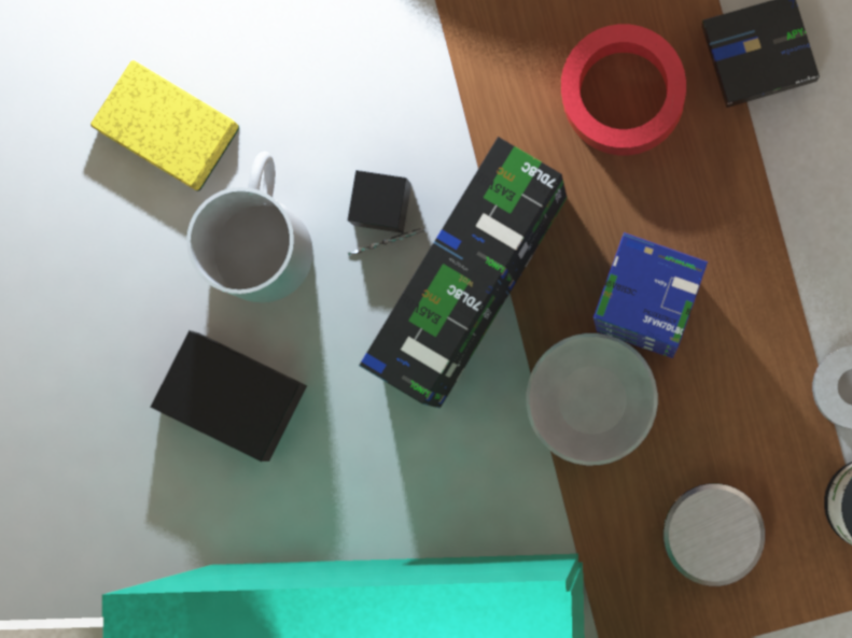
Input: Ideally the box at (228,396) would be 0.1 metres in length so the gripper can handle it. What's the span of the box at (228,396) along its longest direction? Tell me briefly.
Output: The span of the box at (228,396) along its longest direction is 0.11 metres.
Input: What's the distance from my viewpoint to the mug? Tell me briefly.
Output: The mug is at a depth of 1.84 metres.
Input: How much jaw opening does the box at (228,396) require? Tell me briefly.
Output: The box at (228,396) measures 0.07 metres across.
